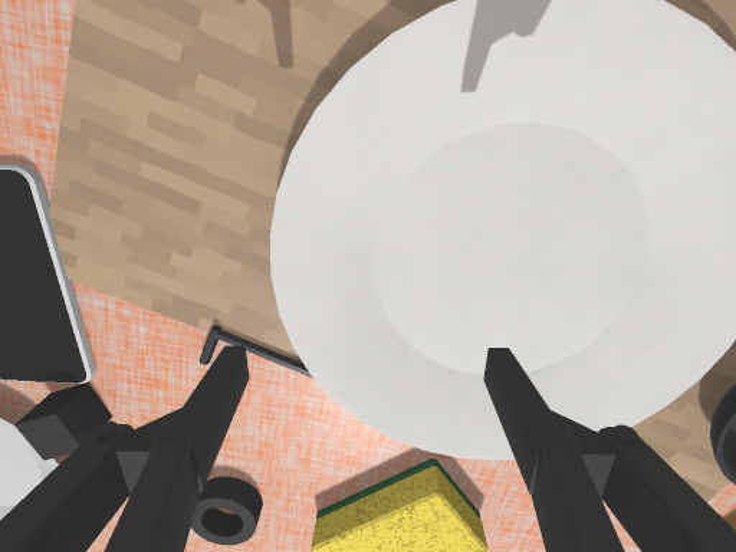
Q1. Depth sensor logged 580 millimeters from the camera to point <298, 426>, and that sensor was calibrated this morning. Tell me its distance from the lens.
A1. 580 millimeters

